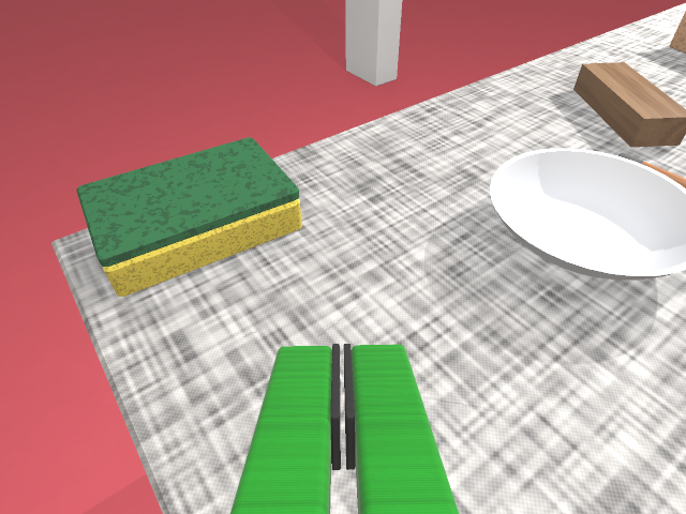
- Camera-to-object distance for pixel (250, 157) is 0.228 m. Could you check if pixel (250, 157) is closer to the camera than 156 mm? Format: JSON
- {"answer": false}
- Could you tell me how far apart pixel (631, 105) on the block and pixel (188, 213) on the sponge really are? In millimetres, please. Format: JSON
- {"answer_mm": 266}
